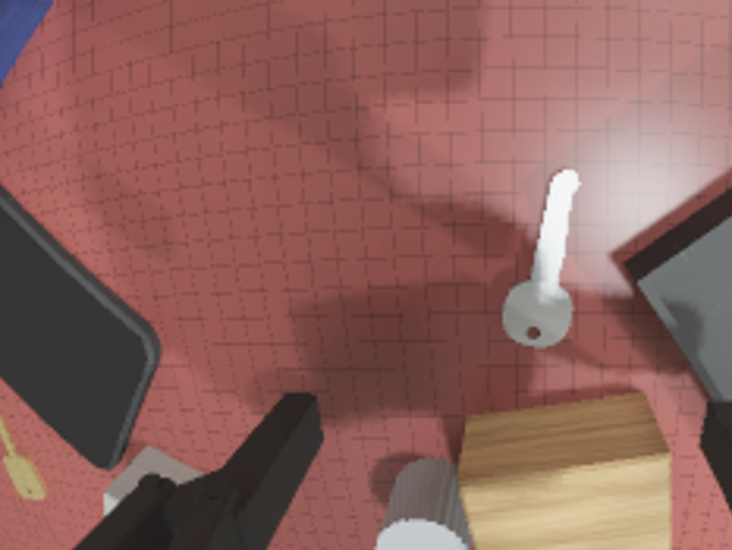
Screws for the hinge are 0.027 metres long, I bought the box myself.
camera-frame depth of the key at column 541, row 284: 0.146 metres.
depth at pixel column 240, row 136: 0.161 metres.
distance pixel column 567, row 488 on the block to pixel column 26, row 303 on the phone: 0.2 metres.
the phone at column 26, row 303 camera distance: 0.192 metres.
